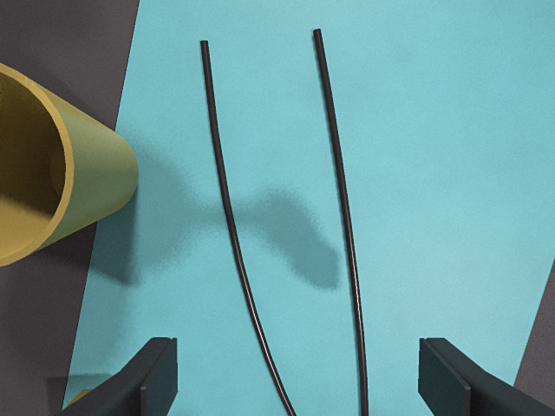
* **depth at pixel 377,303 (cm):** 23.7
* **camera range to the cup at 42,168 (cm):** 22.4
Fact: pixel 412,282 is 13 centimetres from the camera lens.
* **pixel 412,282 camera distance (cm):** 13
